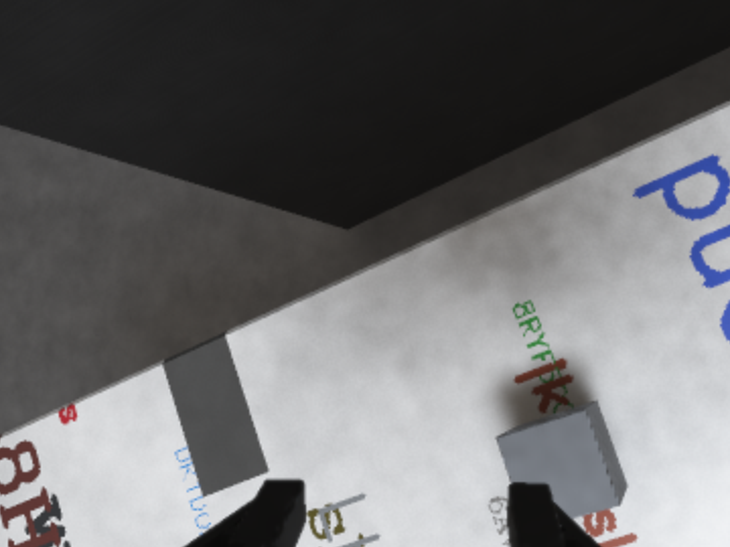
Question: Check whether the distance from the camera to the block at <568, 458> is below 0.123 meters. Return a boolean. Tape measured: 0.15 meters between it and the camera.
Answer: False

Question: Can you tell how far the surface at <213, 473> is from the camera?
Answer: About 0.21 meters

